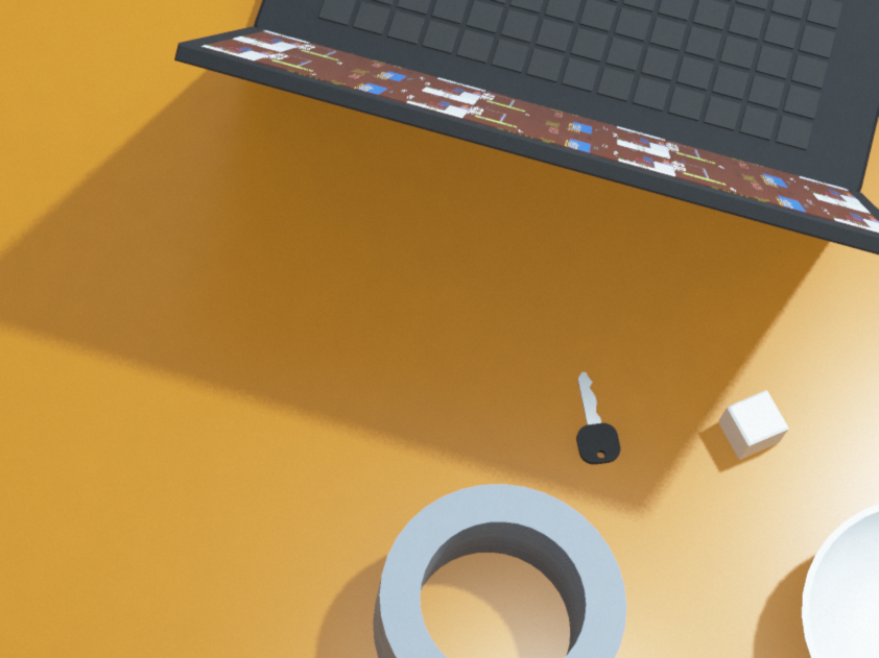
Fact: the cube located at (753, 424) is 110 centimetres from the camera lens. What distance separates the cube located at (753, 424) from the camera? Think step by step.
Depth = 110.0 cm, as given
So the depth is 110.0 cm.
